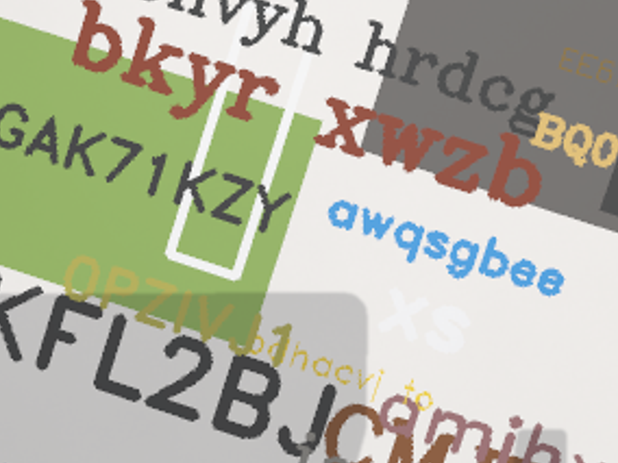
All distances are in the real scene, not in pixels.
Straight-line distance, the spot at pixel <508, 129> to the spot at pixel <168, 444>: 9 centimetres.
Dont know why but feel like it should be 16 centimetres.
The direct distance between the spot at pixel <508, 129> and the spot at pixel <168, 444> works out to 9 centimetres.
